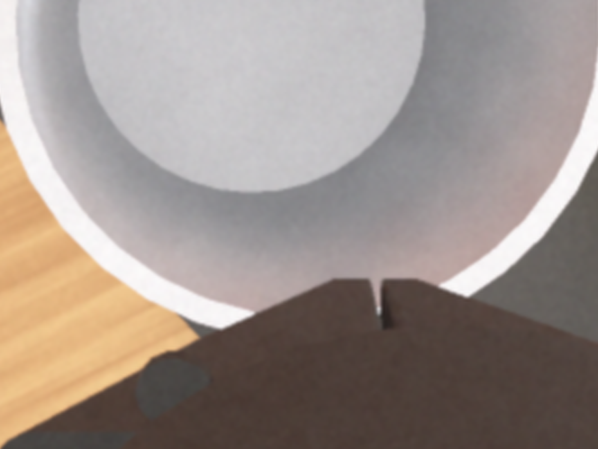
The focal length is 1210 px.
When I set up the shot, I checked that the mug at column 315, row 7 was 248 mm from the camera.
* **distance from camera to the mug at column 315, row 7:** 248 mm
